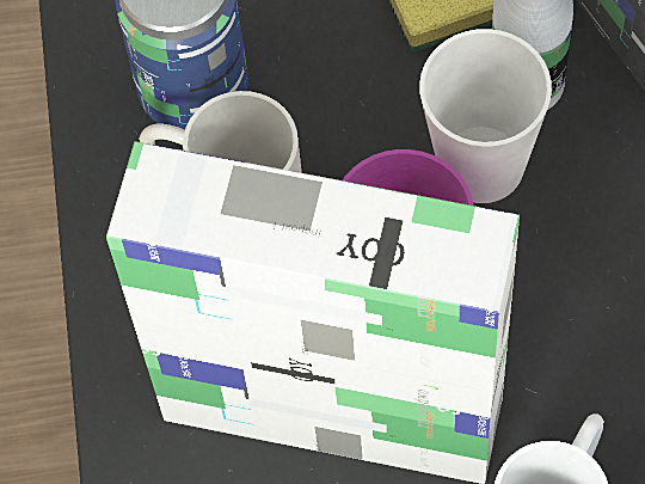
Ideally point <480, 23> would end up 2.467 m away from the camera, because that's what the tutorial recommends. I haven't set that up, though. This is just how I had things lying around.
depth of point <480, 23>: 1.559 m.
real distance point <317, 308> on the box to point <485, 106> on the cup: 0.338 m.
